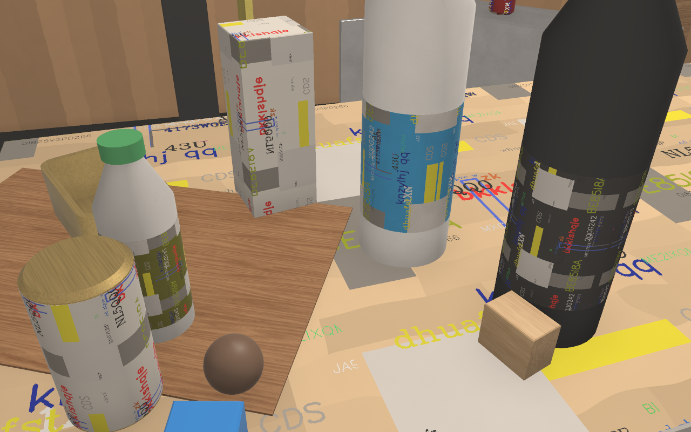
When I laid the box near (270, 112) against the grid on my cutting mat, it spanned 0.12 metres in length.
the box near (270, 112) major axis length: 0.12 metres
